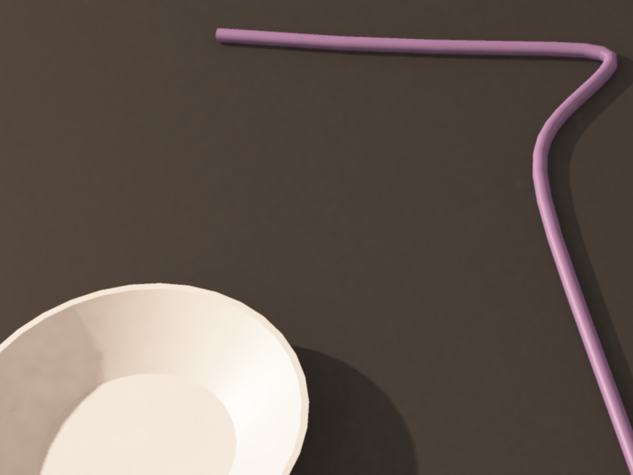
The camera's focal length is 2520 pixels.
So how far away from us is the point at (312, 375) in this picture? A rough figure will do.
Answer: around 106 cm
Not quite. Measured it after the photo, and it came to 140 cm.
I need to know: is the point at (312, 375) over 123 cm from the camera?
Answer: yes
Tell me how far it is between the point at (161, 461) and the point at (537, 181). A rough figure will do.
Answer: around 28 cm
